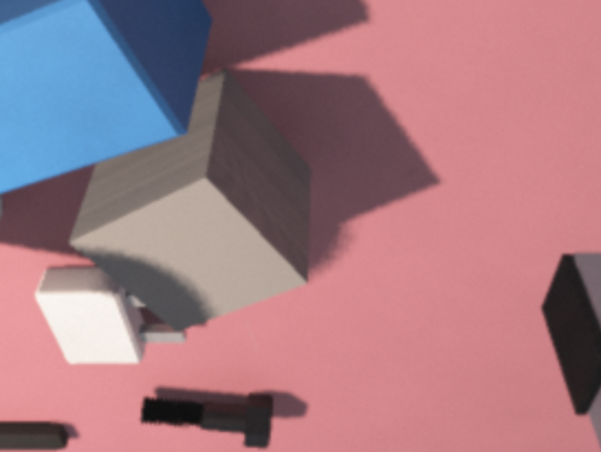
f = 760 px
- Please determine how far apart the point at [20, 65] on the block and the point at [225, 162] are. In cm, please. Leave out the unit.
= 5.7
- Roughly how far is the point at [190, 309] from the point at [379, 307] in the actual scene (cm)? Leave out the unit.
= 9.2
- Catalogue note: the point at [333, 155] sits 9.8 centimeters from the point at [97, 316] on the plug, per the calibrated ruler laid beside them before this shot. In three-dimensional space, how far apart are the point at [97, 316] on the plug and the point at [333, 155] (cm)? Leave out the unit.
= 9.8
